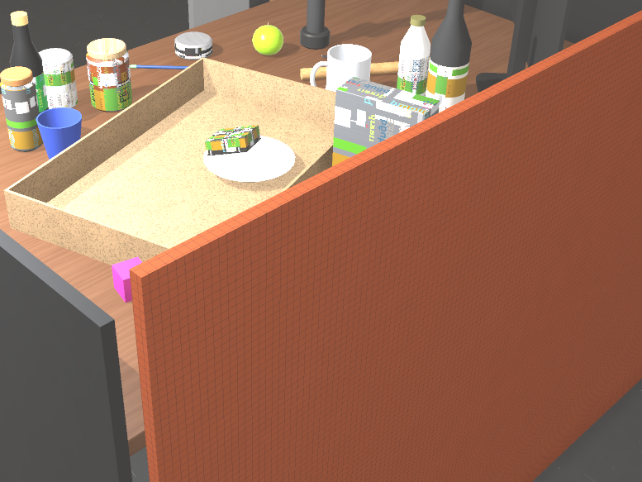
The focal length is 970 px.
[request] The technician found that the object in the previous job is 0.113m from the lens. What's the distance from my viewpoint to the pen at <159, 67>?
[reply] Roughly 2.141m from the viewpoint.
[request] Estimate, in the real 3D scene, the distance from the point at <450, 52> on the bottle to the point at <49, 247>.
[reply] approx 0.819m
